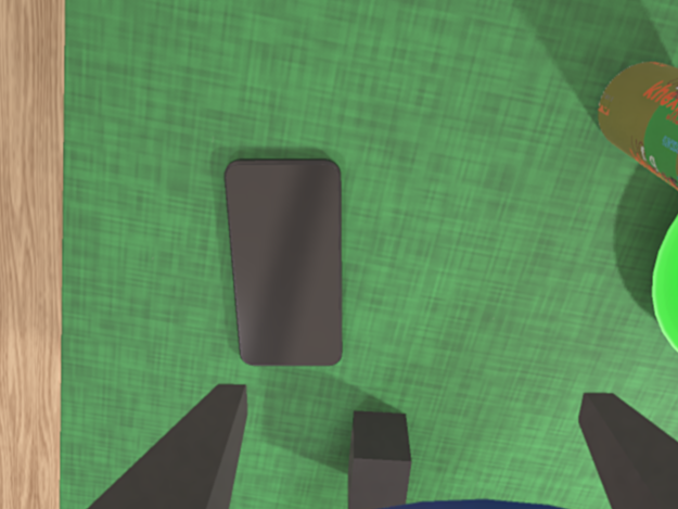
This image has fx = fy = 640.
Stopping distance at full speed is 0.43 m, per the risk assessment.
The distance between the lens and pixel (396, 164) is 0.4 m.
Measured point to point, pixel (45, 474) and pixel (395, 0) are 1.44 m apart.
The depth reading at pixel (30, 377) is 1.34 m.
